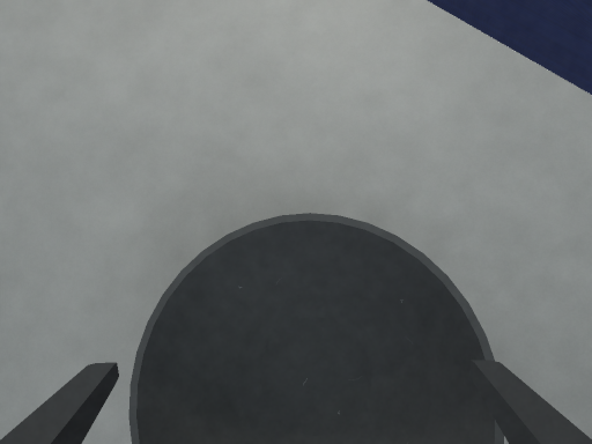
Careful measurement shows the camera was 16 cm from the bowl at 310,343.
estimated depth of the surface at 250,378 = 15.9 cm
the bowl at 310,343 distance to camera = 16 cm
